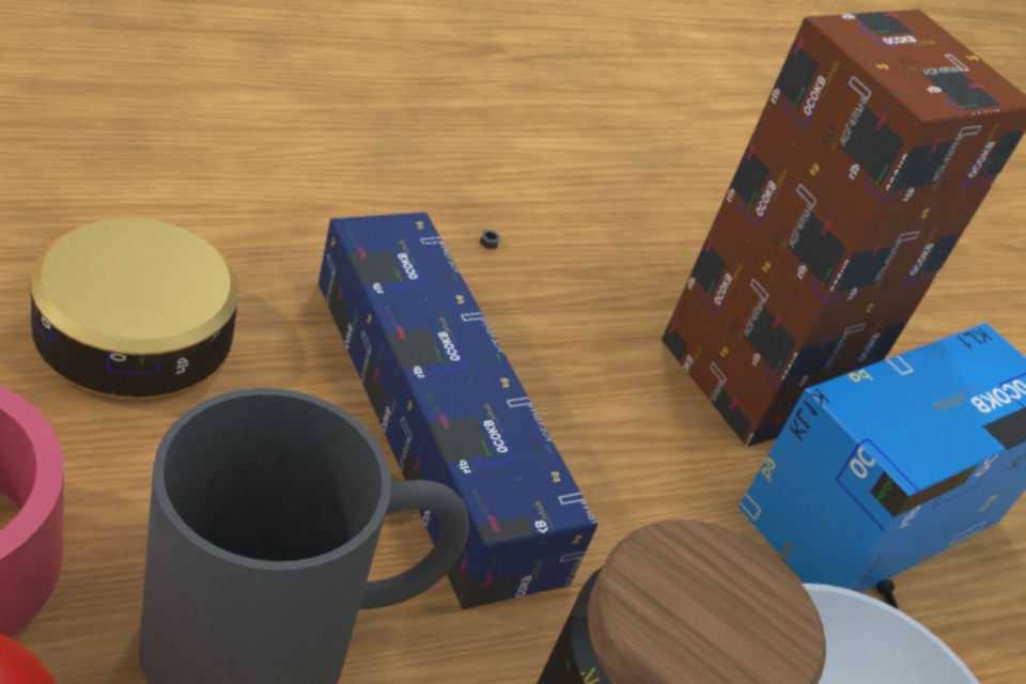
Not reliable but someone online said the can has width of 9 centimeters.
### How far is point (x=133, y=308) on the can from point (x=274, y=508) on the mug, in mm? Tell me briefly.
About 118 mm apart.

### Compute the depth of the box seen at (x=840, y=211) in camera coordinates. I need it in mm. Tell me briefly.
I'd say 520 mm.

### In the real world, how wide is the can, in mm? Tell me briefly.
About 82 mm.

